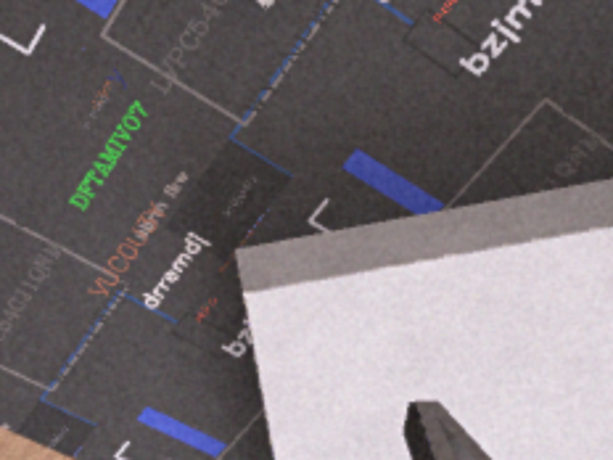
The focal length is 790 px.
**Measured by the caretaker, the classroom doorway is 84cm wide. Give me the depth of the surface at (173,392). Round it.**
approx. 42cm

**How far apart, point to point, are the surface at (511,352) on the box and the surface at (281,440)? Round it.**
approx. 12cm

